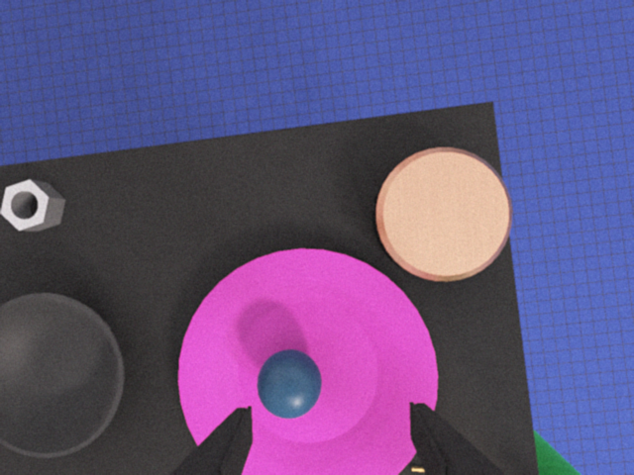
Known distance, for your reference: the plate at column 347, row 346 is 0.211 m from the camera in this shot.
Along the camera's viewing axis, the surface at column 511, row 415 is 0.209 m out.
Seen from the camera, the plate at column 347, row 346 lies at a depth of 0.211 m.
